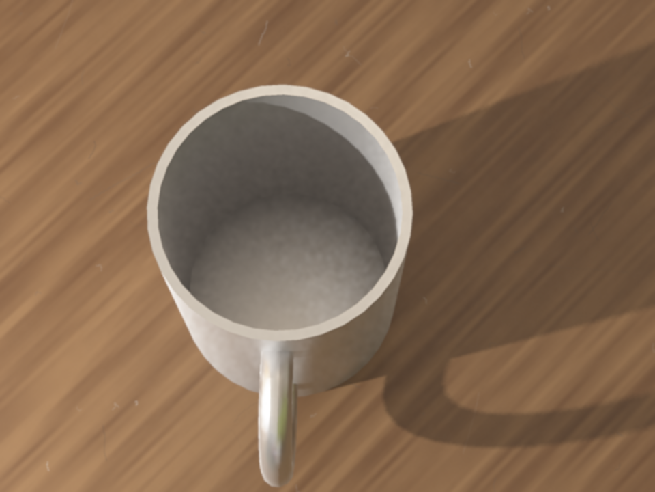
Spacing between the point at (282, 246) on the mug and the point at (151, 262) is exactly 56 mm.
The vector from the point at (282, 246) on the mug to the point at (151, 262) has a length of 56 mm.
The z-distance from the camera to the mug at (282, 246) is 619 mm.
